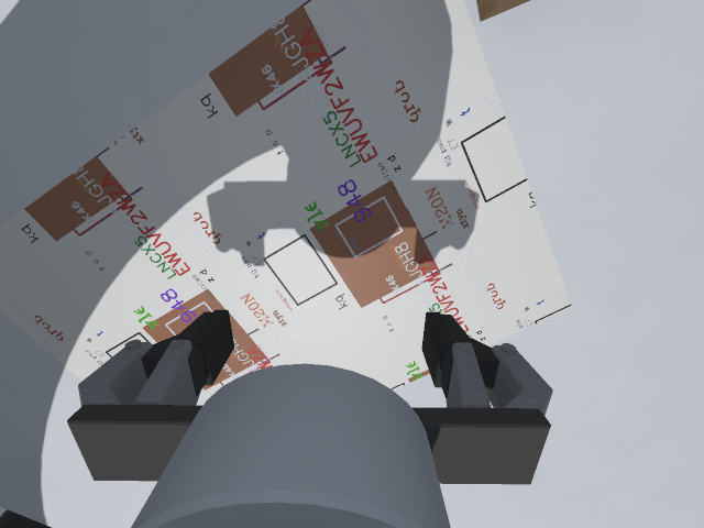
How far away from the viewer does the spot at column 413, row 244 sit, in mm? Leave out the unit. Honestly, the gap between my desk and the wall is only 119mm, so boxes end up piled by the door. 169
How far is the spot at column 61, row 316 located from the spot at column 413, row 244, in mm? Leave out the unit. 213
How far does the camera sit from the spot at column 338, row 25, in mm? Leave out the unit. 132
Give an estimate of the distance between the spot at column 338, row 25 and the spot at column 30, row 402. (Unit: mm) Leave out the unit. 297
